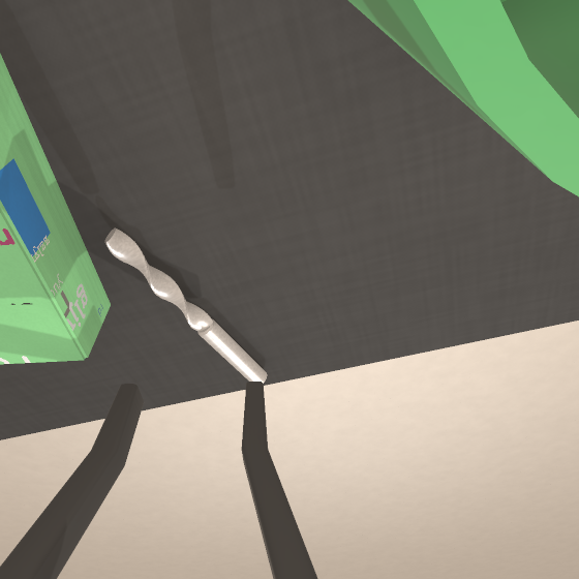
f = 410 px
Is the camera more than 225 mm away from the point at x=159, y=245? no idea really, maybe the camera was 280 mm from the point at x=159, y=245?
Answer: no
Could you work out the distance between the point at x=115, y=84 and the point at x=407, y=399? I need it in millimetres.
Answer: 1507 mm
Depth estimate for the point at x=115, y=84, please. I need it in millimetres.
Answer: 111 mm
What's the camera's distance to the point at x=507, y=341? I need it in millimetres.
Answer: 1280 mm
